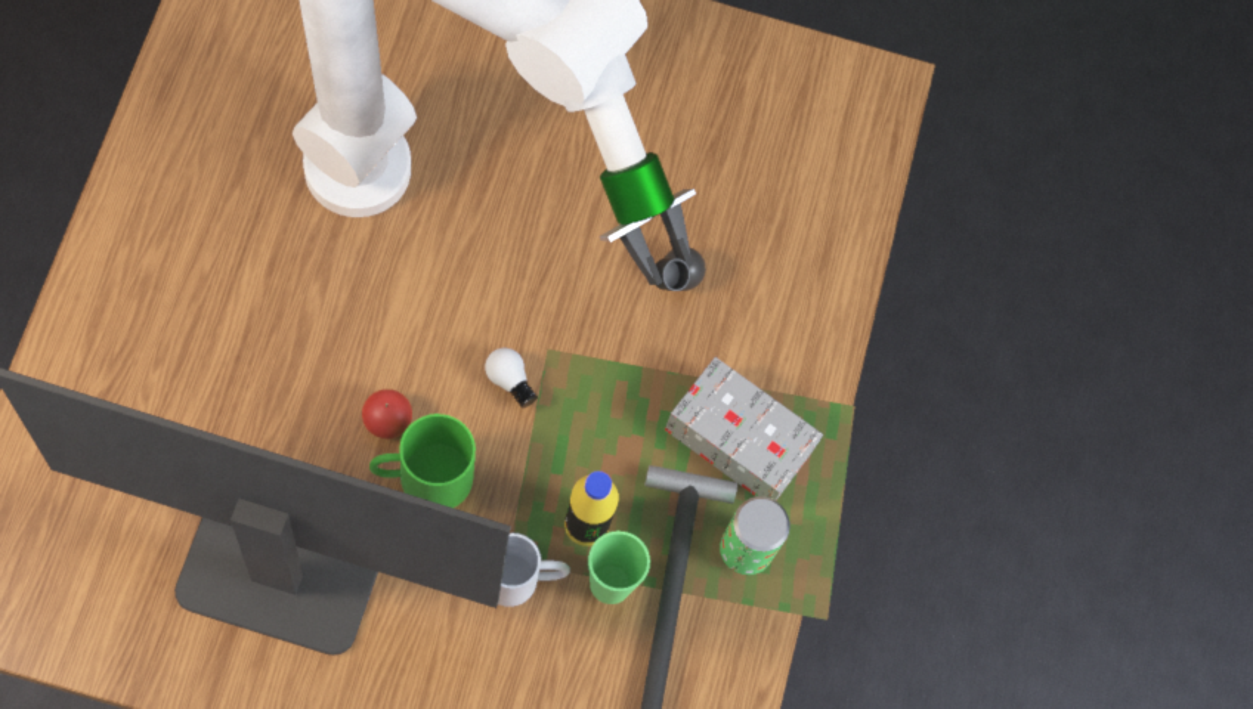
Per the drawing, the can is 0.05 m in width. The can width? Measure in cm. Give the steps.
Physical size = 5.0 cm (as stated)
Answer: 5.0 cm
